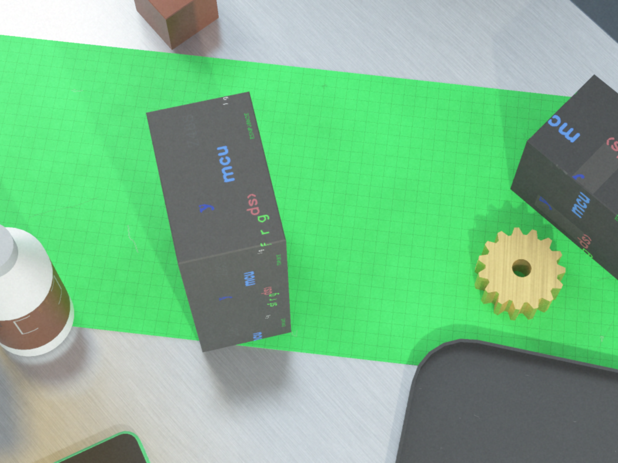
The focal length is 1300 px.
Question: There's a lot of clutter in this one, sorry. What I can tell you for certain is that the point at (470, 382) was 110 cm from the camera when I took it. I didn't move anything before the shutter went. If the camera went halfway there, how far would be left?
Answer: 55 cm

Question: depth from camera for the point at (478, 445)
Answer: around 108 cm

